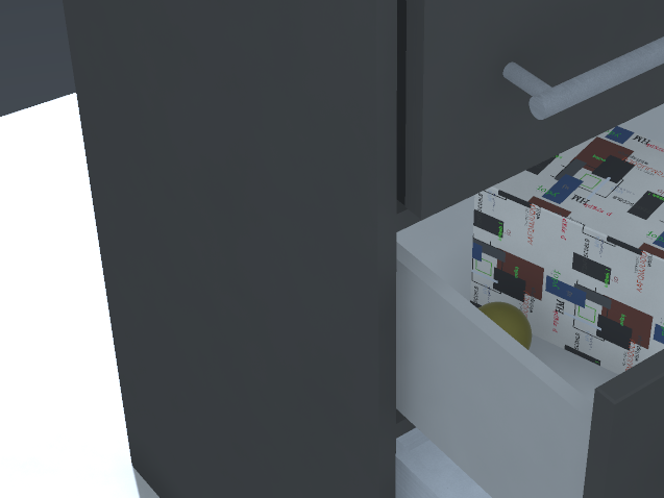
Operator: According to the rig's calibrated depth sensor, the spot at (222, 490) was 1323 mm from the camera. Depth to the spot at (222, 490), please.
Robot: It's 1323 mm away.
